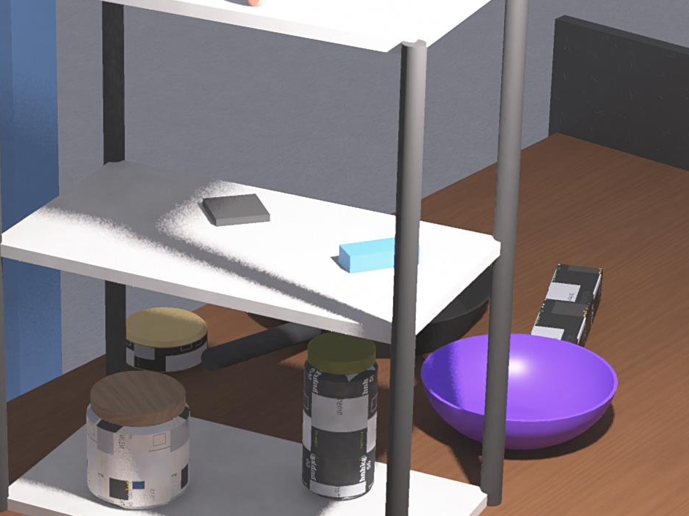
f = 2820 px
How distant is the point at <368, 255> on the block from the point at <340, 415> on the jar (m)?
0.18

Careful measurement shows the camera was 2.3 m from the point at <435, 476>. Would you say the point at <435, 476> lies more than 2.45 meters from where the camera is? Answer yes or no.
No.

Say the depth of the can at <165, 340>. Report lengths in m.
2.47

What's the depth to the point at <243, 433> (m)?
2.36

